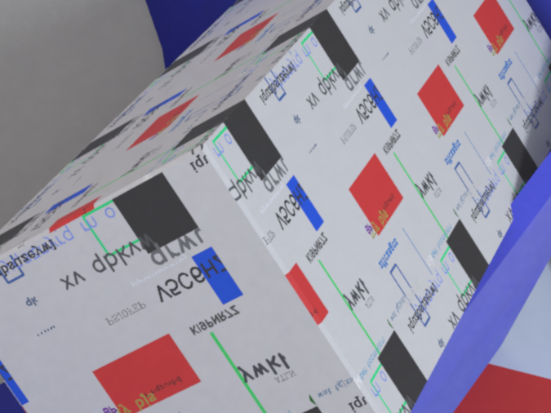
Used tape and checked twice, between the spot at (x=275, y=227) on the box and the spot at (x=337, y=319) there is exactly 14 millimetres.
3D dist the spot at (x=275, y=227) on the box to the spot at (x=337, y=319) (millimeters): 14
